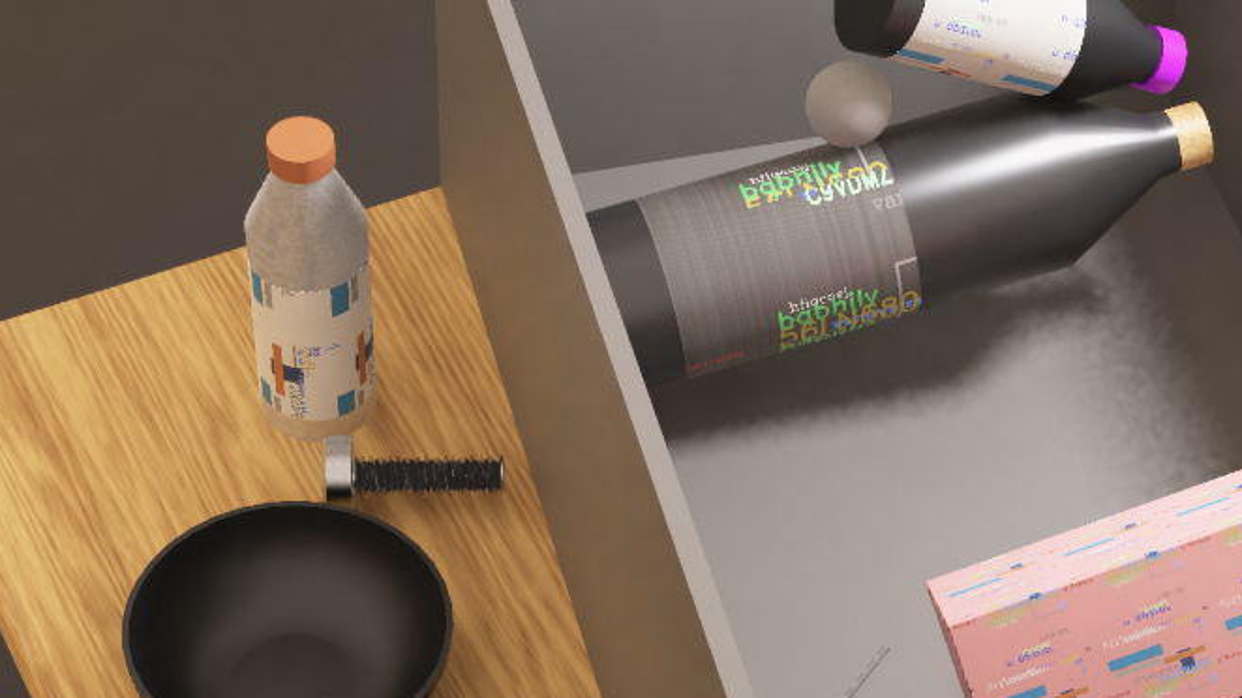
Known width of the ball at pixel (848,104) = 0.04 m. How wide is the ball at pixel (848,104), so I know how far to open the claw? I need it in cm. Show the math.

True size = 4.0 cm (your figure)
Answer: 4.0 cm
